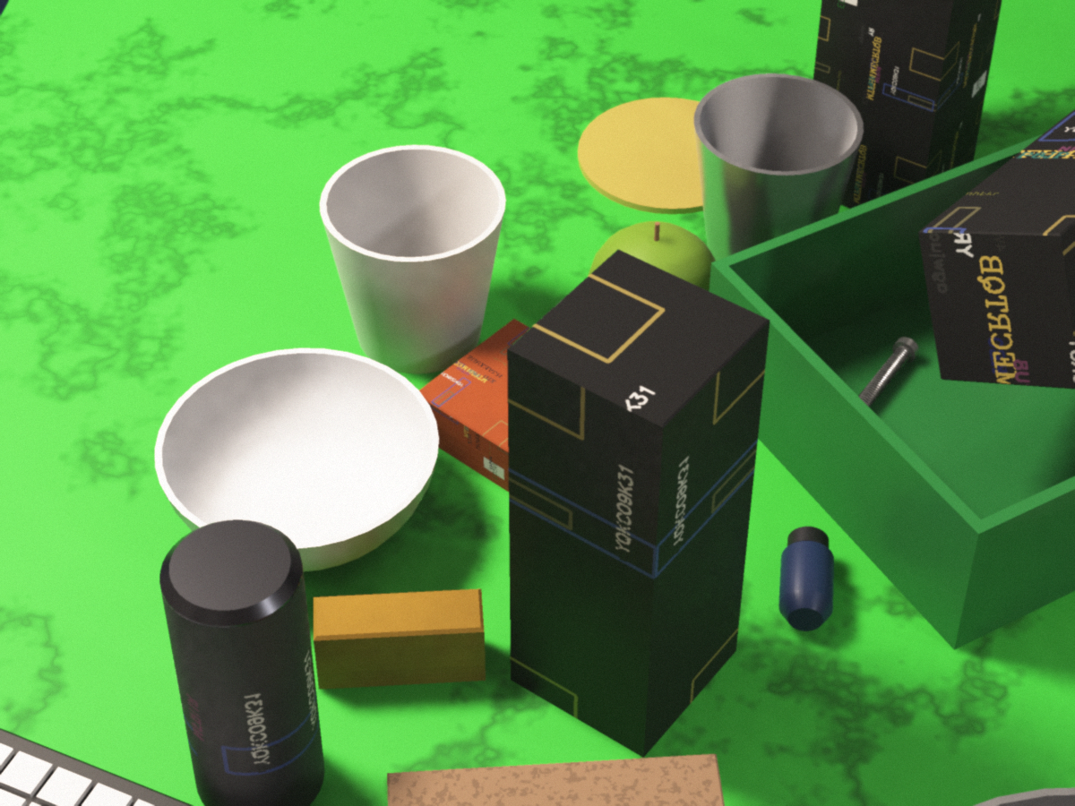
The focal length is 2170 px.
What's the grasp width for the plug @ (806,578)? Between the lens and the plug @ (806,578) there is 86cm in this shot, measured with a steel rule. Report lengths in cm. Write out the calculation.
Depth = 86.0 cm, as given
Endpoints: (780, 577), (833, 579)
Size in the image = √((833 - 780)² + (579 - 577)²) = 53 px
Physical size = depth · size in the image / focal length = 86.0 · 53 / 2170 = 2.1 cm
